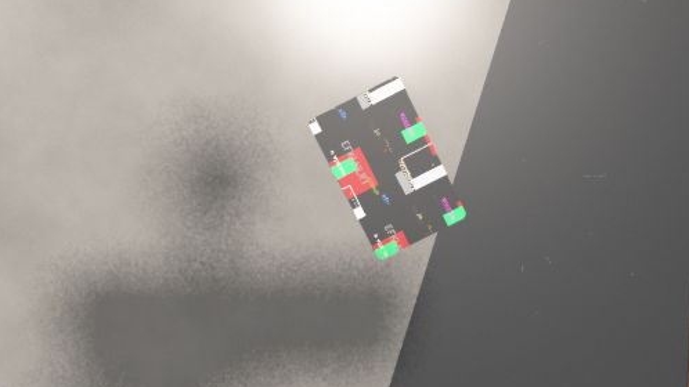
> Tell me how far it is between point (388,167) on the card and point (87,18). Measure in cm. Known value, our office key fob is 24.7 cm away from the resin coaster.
17.1
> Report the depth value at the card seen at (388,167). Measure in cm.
41.3
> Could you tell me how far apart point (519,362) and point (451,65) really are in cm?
17.4
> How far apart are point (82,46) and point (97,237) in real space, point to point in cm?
10
